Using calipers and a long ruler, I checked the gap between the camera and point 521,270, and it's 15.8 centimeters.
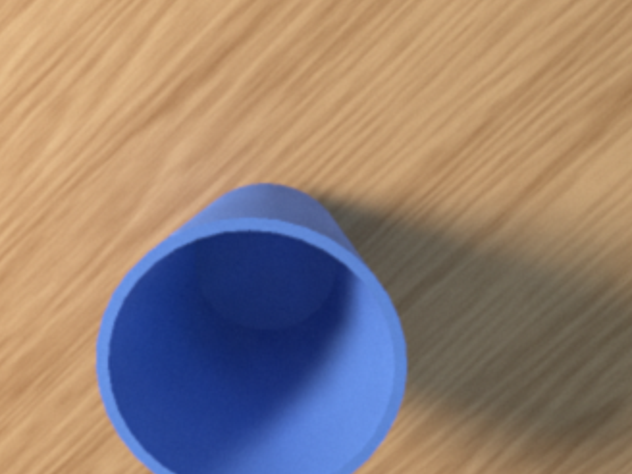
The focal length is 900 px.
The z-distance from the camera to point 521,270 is 15.8 centimeters.
